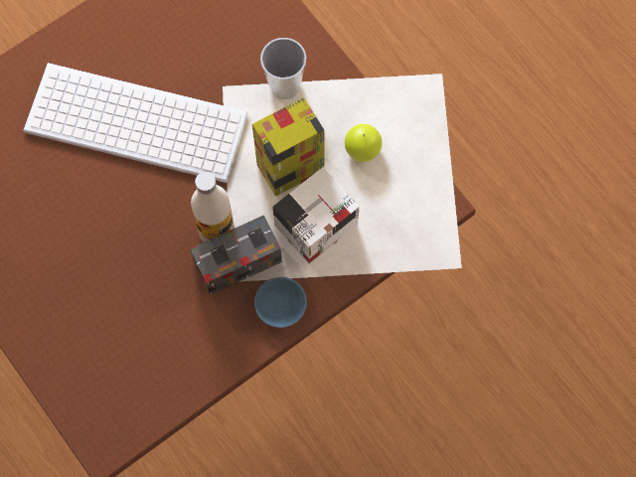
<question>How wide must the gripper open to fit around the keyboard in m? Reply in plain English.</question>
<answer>Something like 0.13 m.</answer>
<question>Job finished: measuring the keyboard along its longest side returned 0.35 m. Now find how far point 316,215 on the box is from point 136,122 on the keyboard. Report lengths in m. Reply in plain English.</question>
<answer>Straight line: 0.36 m.</answer>
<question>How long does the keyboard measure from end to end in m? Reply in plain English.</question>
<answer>It's 0.35 m.</answer>
